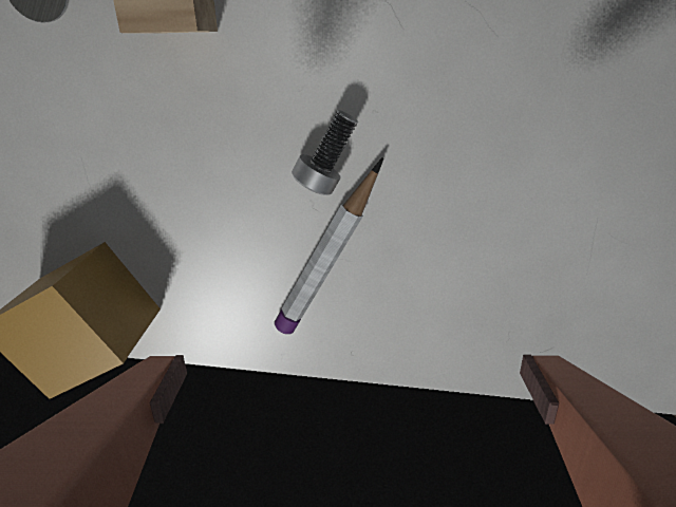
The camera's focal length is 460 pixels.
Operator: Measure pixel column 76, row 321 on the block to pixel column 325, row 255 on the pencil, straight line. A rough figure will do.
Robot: 10 centimetres.
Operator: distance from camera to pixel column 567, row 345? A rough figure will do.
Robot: 23 centimetres.
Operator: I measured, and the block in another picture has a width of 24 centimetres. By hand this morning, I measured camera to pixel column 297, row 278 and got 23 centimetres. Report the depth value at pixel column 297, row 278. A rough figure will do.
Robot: 23 centimetres.
